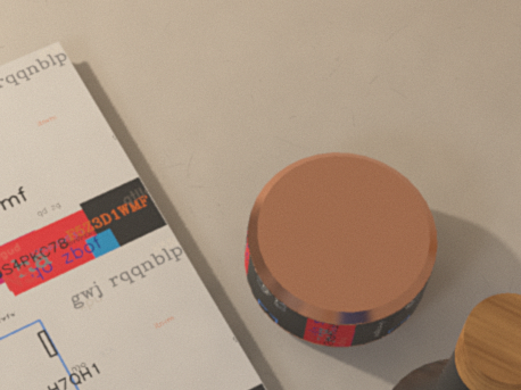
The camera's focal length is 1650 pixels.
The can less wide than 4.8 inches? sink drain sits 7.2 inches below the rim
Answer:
Yes.
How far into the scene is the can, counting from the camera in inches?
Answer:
28.6 inches.
